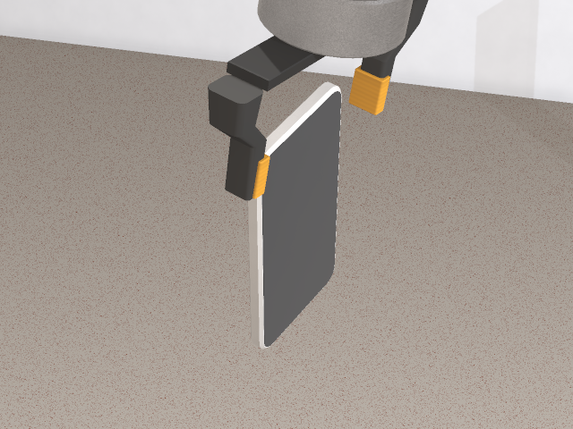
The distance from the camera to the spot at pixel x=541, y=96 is 3522 mm.
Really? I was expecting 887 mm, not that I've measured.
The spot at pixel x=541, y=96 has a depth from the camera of 3522 mm.
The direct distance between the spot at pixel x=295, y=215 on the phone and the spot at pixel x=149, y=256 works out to 1944 mm.
